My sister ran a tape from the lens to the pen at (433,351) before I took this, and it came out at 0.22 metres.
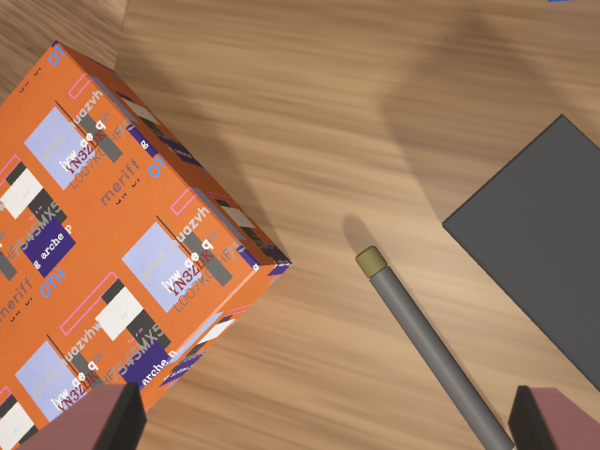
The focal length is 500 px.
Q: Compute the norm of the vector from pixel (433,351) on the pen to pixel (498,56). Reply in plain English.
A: It comes to 0.141 metres.
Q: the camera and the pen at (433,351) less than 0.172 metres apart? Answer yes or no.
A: No
